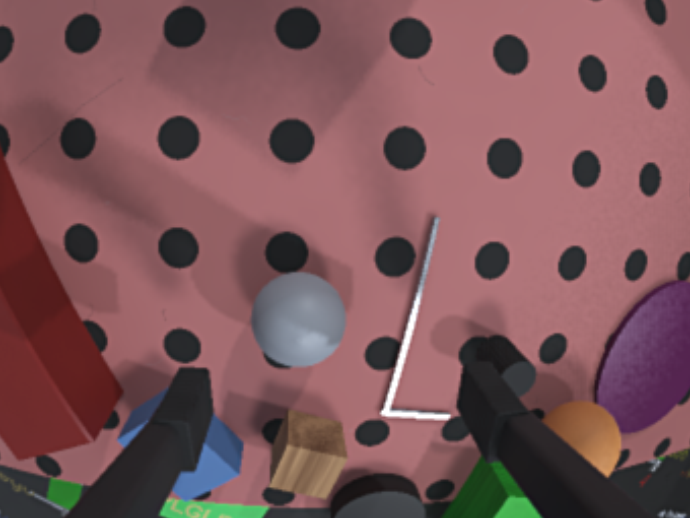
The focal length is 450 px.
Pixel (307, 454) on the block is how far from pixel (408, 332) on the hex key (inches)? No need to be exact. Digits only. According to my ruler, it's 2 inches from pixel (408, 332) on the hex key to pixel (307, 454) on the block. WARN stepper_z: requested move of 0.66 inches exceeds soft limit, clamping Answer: 2
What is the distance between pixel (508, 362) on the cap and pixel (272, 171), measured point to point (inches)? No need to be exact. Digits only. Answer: 4
